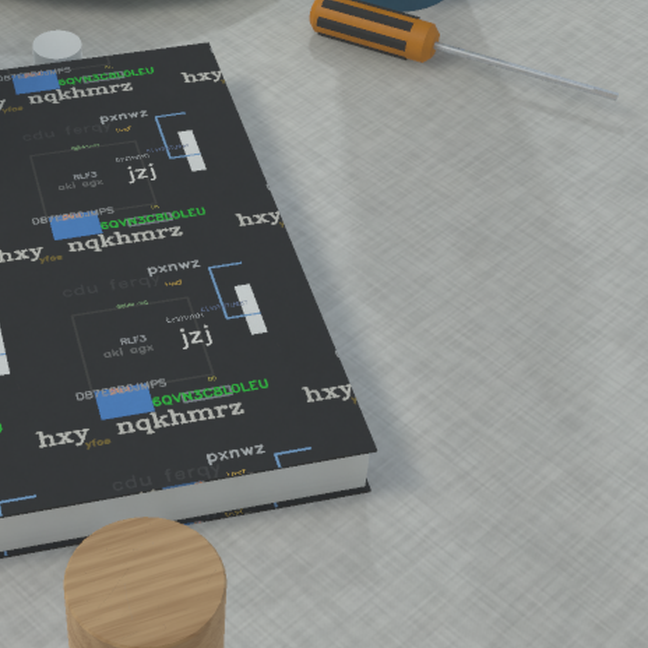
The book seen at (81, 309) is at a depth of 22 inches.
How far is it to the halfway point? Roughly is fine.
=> 11 inches
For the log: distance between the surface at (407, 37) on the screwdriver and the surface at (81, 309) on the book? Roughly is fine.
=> 9 inches
